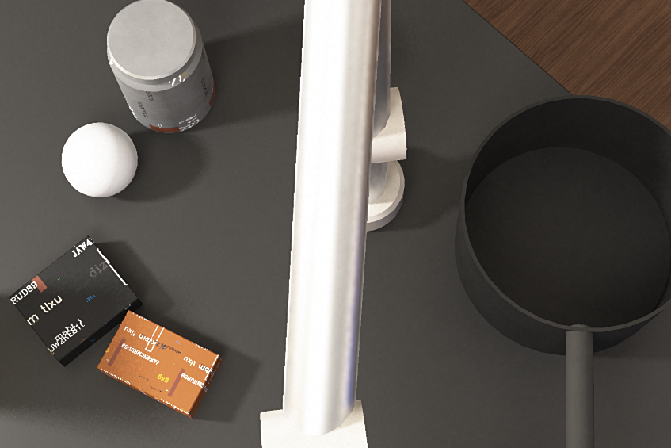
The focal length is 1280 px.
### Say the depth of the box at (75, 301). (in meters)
roughly 1.112 m

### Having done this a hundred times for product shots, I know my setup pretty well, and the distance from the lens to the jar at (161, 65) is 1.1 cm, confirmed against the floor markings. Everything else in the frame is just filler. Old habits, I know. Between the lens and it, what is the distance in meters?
Roughly 1.067 m. The 1.1 cm figure must have the wrong number or unit.

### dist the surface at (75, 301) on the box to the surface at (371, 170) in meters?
roughly 0.287 m

